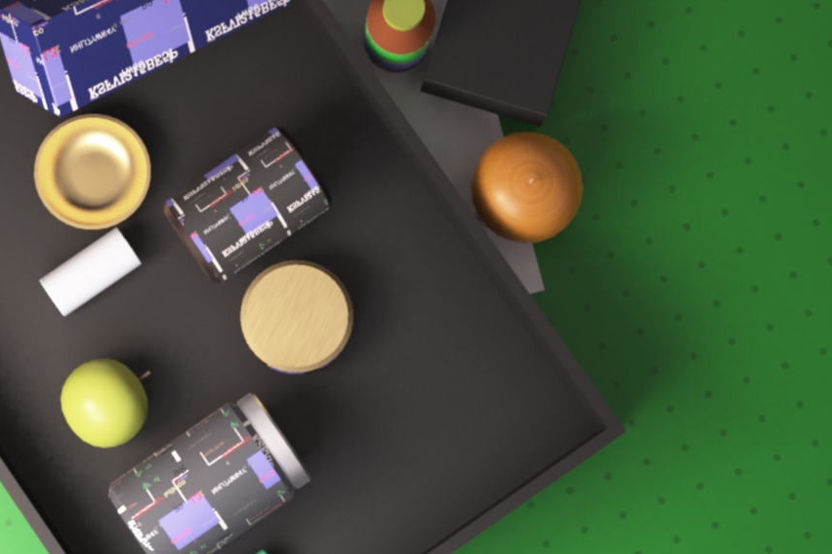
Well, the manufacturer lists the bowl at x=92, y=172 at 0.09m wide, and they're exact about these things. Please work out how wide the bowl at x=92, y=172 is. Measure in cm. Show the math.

Physical size ≈ 9.0 cm (given)
Answer: 9.0 cm
